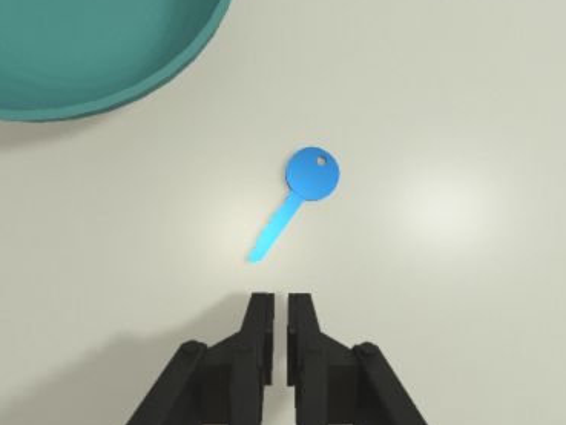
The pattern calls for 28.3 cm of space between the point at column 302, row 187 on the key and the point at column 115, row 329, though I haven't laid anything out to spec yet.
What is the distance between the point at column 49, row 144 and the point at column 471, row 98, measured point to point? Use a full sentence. A string stretched from the point at column 49, row 144 to the point at column 471, row 98 would measure 18 cm.
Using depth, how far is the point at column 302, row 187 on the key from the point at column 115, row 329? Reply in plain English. Straight-line distance, the point at column 302, row 187 on the key to the point at column 115, row 329: 8.7 cm.
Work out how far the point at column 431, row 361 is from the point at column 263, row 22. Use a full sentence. As the crow flies, the point at column 431, row 361 to the point at column 263, row 22 is 15.9 cm.
